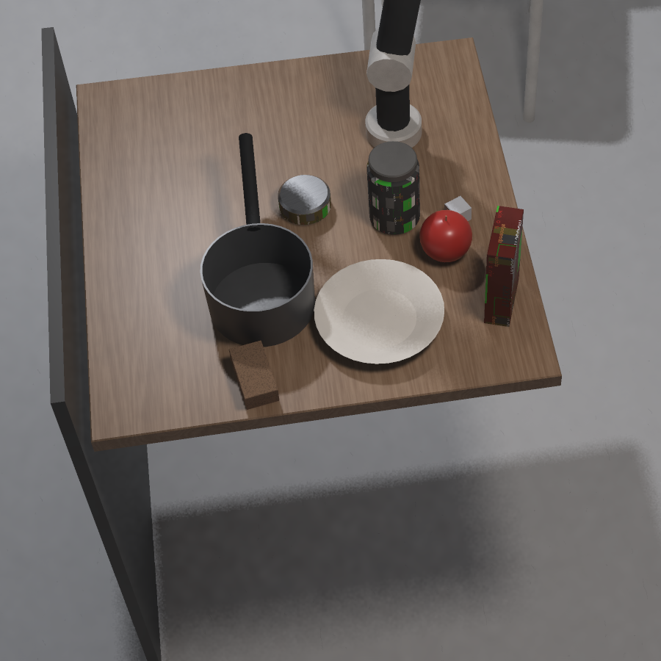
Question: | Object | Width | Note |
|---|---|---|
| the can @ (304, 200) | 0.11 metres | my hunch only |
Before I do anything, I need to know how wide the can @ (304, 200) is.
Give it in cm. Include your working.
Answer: Distance from the camera ≈ 245.7 cm
Edge pixels: (278, 202), (330, 197)
Span in the image = √((330 - 278)² + (202 - 197)²) = 52 px
Focal length ≈ 1520 px
True span = distance from the camera × span in the image / focal length = 245.7 × 52 / 1520 = 8.4 cm
